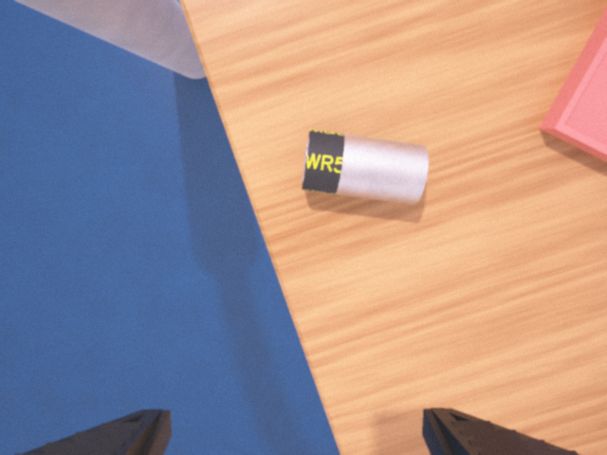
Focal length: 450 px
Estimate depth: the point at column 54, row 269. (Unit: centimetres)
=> The distance between the lens and the point at column 54, row 269 is 95.2 cm.
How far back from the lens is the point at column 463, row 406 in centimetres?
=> The point at column 463, row 406 has a depth from the camera of 23.6 cm.
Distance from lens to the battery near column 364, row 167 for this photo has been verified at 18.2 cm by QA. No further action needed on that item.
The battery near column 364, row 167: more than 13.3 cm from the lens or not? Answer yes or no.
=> yes
